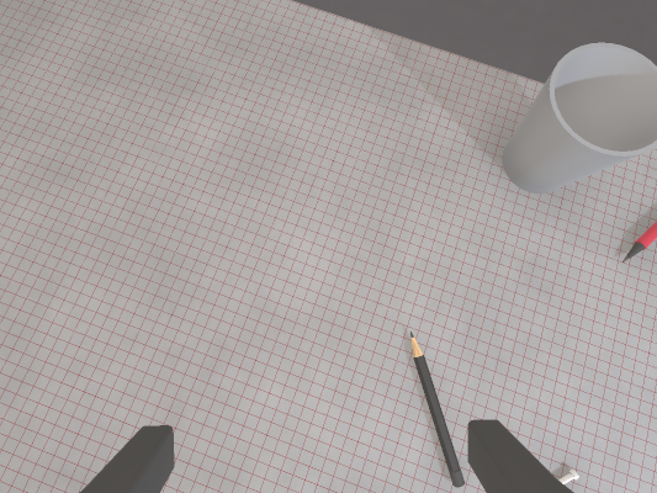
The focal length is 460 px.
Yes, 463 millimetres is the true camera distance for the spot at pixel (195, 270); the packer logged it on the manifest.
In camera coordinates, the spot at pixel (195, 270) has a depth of 463 millimetres.
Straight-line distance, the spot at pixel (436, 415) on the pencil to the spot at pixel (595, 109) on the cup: 330 millimetres.
